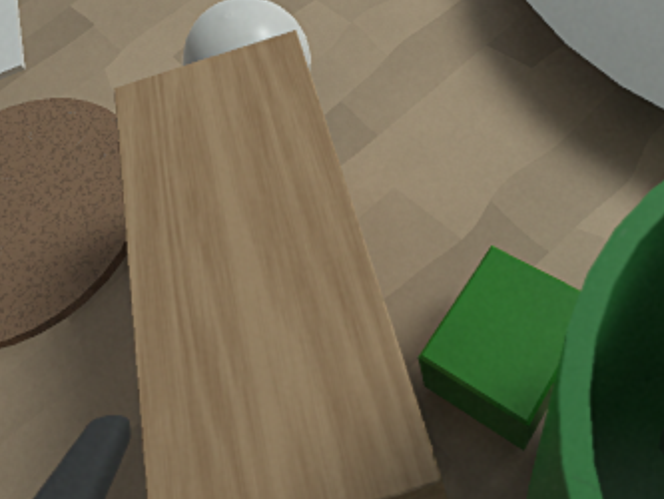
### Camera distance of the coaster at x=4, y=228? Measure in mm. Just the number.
218

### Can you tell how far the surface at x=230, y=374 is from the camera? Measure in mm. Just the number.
126

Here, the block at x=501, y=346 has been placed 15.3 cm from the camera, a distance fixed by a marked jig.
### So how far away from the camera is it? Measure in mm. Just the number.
153

